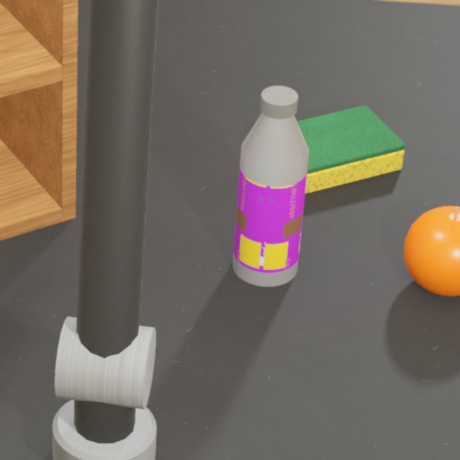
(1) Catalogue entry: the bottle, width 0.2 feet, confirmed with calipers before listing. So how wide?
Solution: 0.2 feet
